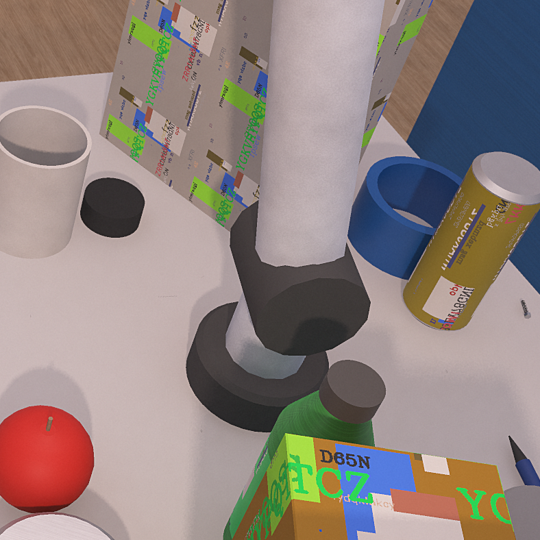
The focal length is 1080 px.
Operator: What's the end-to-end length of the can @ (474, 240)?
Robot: about 13.9cm
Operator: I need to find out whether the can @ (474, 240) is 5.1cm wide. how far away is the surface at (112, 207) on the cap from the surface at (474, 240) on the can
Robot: about 25.6cm
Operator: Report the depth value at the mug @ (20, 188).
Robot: about 72.8cm
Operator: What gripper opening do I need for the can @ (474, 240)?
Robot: about 5.2cm
